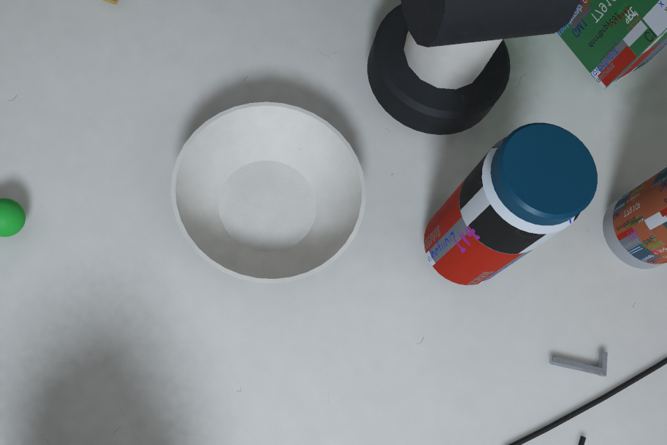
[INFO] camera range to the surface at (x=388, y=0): 566 mm
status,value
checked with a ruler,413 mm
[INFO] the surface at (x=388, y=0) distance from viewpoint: 413 mm
